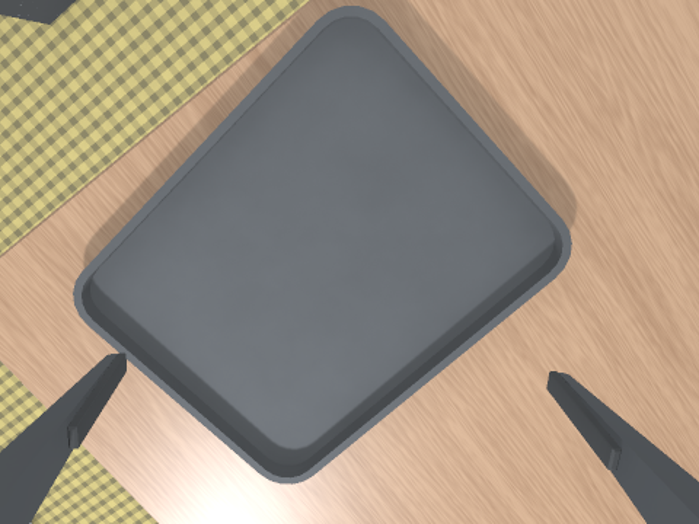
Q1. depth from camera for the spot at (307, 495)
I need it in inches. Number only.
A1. 20.3

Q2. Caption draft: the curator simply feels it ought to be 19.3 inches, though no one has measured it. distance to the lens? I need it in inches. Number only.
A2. 20.3

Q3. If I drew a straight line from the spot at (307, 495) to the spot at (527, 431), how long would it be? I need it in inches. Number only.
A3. 7.8

